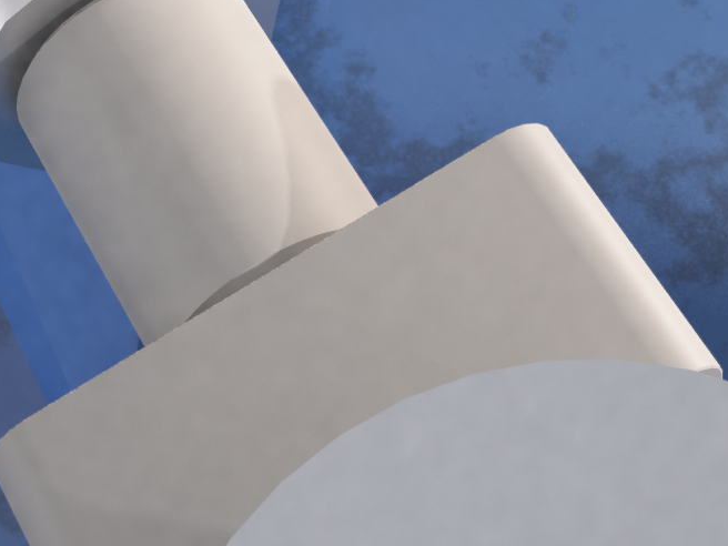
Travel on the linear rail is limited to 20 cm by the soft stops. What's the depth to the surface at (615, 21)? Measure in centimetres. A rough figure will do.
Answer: The distance from the camera to the surface at (615, 21) is 150 cm.
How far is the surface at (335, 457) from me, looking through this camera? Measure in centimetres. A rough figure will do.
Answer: The surface at (335, 457) has a depth from the camera of 19 cm.
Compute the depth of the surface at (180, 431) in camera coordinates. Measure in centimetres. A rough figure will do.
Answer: The depth of the surface at (180, 431) is 33 cm.
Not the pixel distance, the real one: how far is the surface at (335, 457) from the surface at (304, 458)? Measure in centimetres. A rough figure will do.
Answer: From the surface at (335, 457) to the surface at (304, 458) it is 14 cm.
